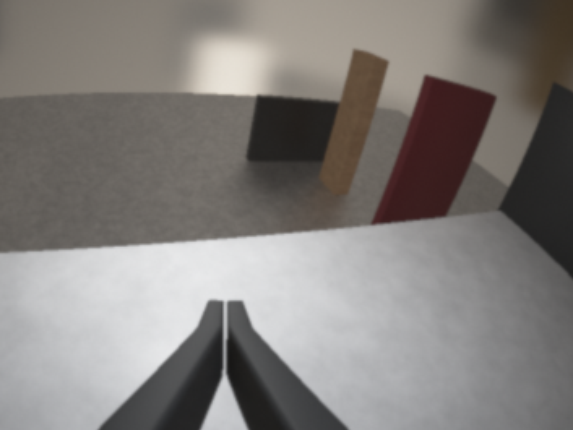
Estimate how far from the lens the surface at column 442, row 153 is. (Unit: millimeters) 1425
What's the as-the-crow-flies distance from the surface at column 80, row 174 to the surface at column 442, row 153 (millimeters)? 2371
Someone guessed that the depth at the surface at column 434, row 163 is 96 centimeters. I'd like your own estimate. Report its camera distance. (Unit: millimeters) 1438
